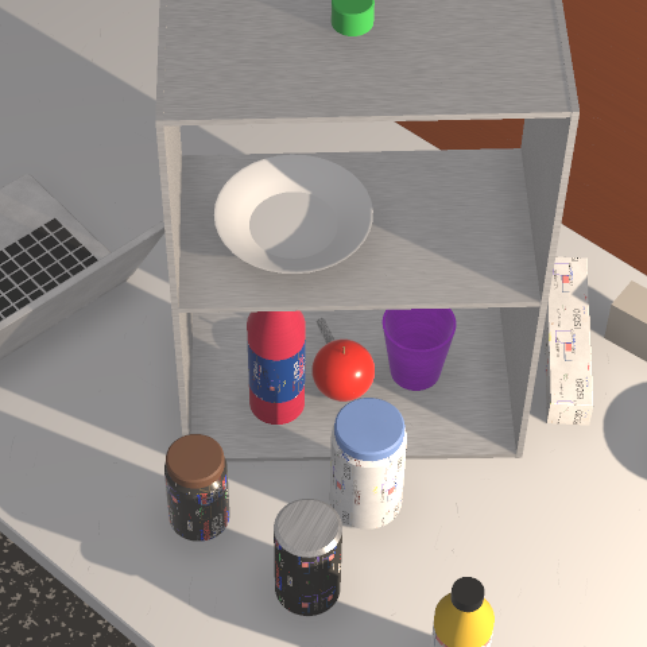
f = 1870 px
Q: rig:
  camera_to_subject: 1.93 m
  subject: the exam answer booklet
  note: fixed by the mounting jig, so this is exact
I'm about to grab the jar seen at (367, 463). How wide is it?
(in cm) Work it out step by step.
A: Depth ≈ 185.8 cm
Edge pixels: (330, 461), (404, 465)
Size in pixels = sqrt((404 - 330)^2 + (465 - 461)^2) = 74 px
True size = depth * size in pixels / focal length = 185.8 * 74 / 1870 = 7.4 cm
